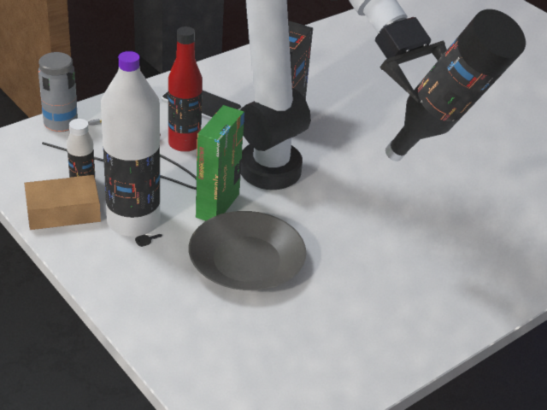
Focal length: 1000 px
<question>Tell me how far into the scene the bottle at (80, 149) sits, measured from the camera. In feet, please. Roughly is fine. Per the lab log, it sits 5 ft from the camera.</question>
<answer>5 ft</answer>
